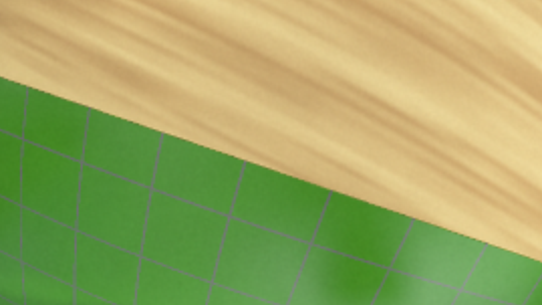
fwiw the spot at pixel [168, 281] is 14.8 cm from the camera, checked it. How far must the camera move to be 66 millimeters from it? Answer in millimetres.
82 millimeters
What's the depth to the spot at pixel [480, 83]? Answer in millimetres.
approximately 113 millimeters
